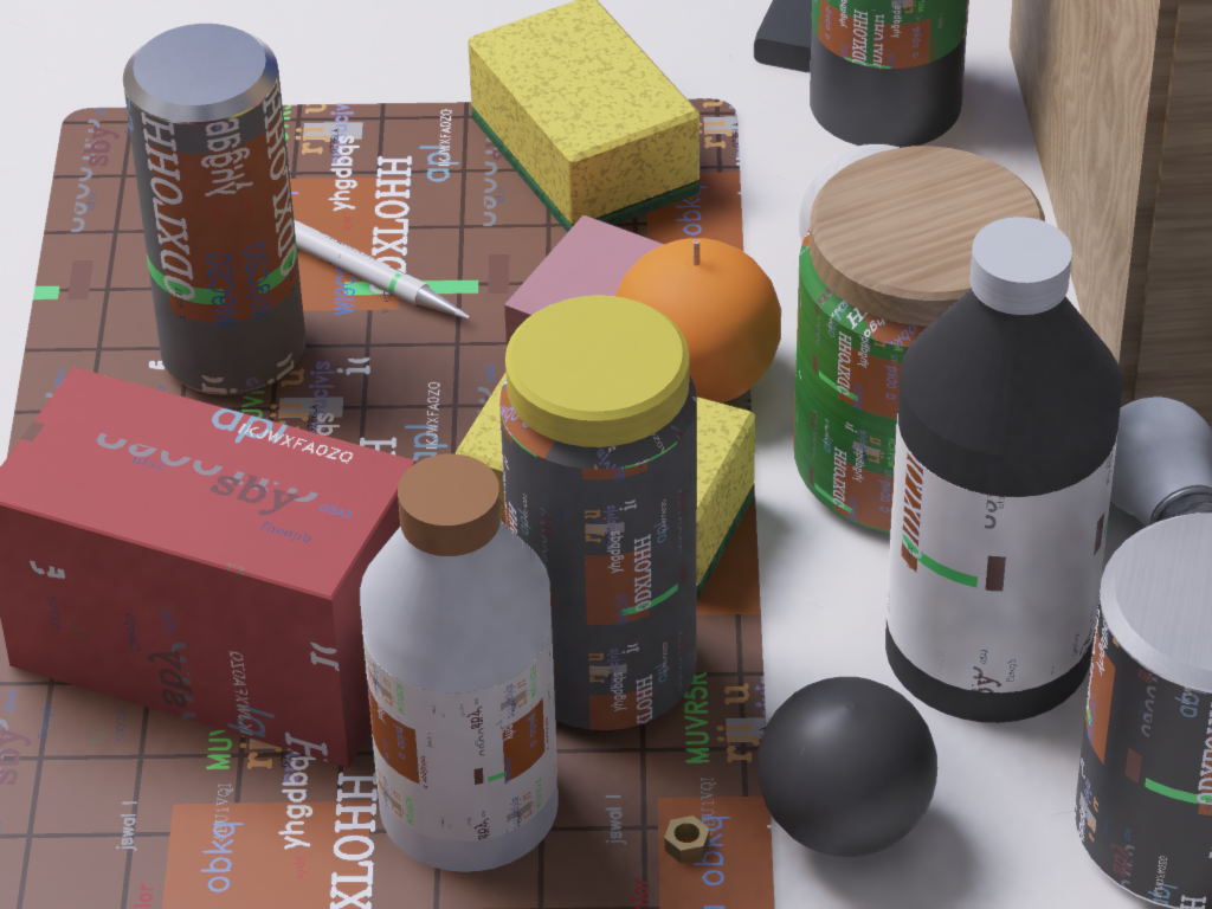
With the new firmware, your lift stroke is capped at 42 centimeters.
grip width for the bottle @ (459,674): 6 centimeters
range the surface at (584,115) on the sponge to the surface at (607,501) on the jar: 28 centimeters
